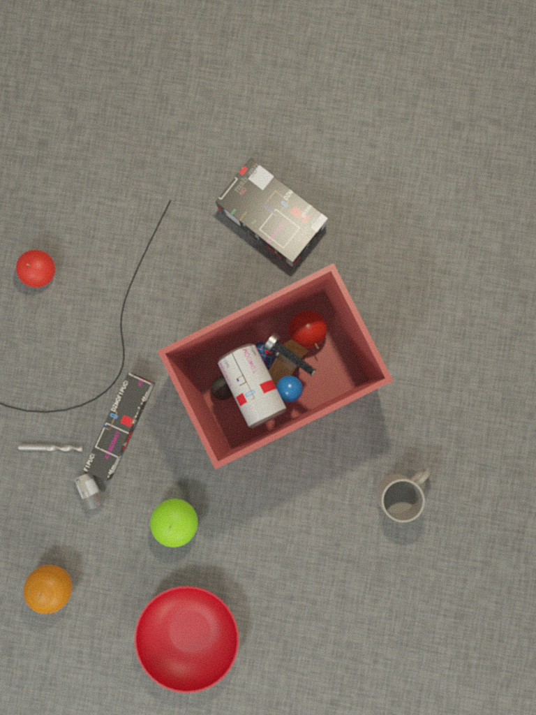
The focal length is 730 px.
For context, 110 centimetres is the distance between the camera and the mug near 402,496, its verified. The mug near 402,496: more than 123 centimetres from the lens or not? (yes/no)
no
